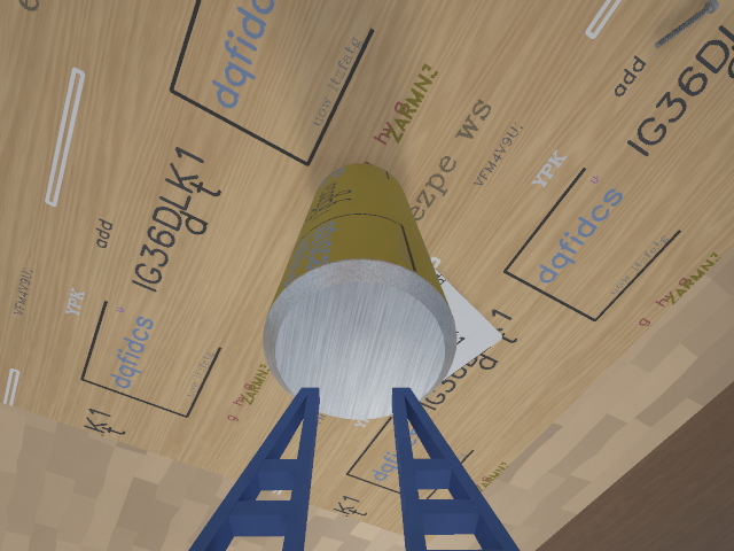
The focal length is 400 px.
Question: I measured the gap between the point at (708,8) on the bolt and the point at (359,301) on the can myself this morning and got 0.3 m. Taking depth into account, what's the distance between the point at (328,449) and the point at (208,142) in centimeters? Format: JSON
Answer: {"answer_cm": 32}

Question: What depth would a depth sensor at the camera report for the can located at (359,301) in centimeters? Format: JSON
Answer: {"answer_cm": 13.3}

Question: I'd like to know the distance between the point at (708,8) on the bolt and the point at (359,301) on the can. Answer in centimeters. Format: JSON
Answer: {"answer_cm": 30}

